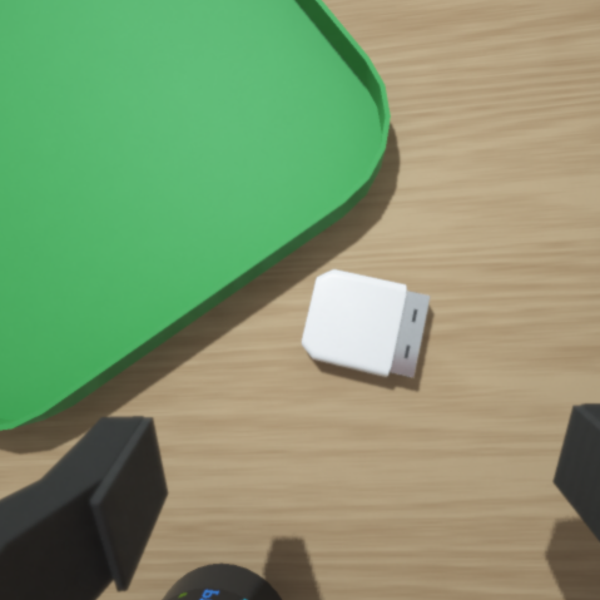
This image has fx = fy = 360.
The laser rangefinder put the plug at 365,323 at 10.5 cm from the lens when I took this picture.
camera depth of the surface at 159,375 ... 11.8 cm.
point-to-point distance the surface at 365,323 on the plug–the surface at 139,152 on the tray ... 9.7 cm.
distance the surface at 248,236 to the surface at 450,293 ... 6.7 cm.
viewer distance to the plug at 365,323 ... 10.5 cm.
